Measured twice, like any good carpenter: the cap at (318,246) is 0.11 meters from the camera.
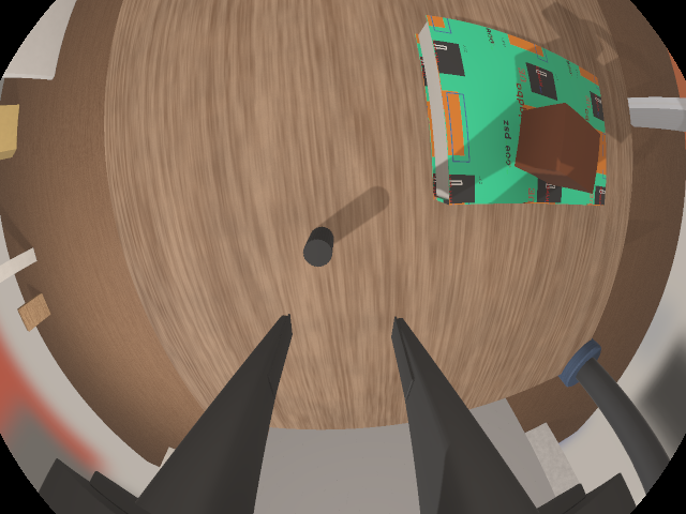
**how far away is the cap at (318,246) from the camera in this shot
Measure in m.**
0.11 meters

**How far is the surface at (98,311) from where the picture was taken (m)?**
Around 0.8 meters

